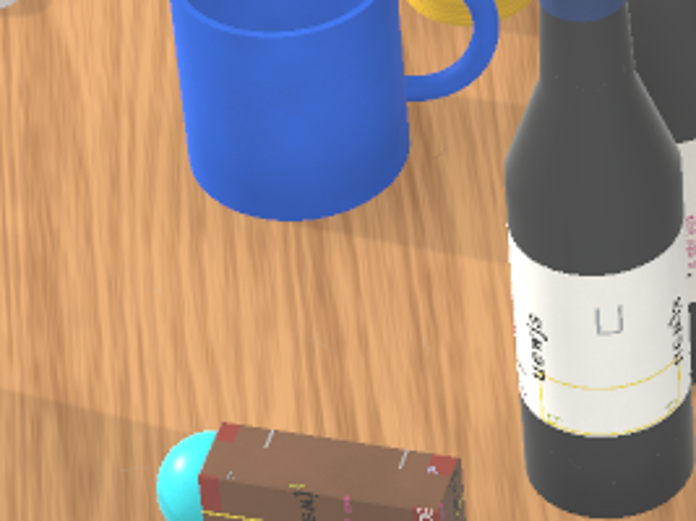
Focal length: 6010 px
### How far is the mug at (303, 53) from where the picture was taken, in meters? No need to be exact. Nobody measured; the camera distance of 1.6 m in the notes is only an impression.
2.2 m

